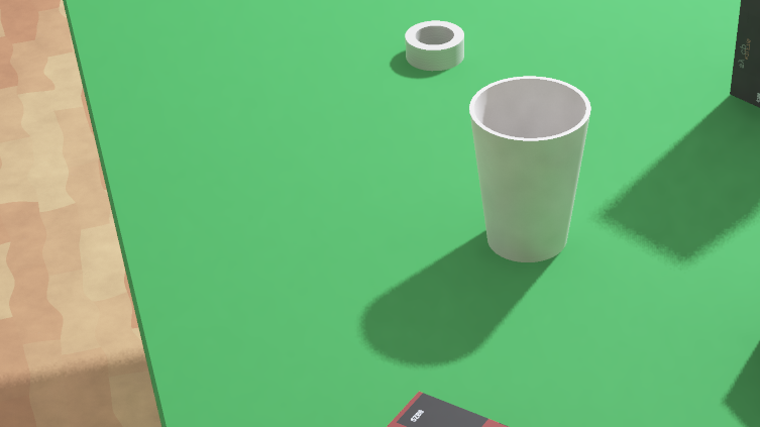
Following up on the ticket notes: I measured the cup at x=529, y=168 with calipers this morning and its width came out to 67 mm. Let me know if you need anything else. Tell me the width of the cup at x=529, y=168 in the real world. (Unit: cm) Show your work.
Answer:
Actual size = 6.7 cm (given)
There's nothing to calculate: the width is 6.7 cm.
